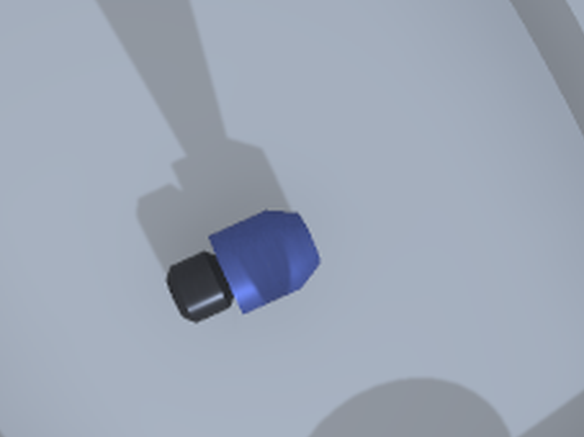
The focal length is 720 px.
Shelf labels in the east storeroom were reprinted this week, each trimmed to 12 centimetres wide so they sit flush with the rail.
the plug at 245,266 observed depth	17 centimetres
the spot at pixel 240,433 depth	20 centimetres
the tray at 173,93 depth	18 centimetres
